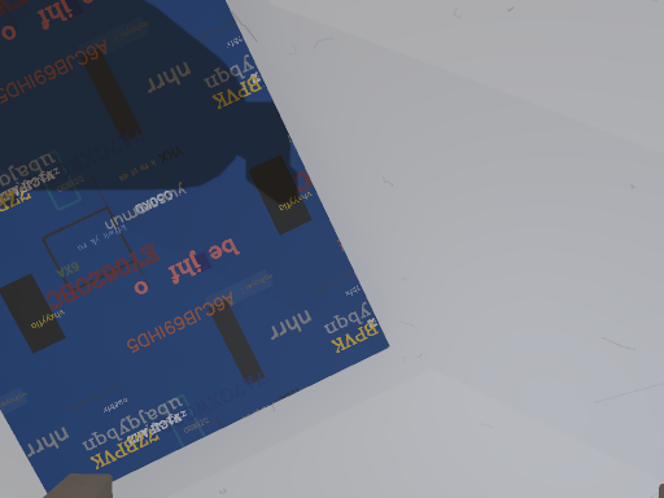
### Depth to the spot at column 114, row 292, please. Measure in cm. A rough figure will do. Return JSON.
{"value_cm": 26}

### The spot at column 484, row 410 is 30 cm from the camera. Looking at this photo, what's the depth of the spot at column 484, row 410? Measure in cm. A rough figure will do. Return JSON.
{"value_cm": 30}

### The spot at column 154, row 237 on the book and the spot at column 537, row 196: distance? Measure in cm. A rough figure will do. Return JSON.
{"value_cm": 17}

